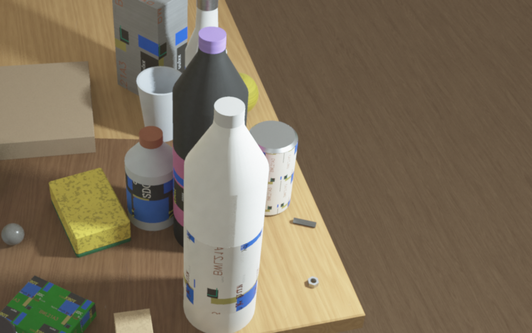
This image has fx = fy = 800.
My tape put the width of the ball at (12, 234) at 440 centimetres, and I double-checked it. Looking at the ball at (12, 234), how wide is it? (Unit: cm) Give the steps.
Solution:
440 centimetres can't be right, so I'll go by the picture.
Distance ~ 101.8 cm
Opposite edges: (4, 242), (20, 226)
Span in the image = sqrt((20 - 4)**2 + (242 - 226)**2) = 23 px
True span = distance * span in the image / focal length = 101.8 * 23 / 800 = 2.9 cm
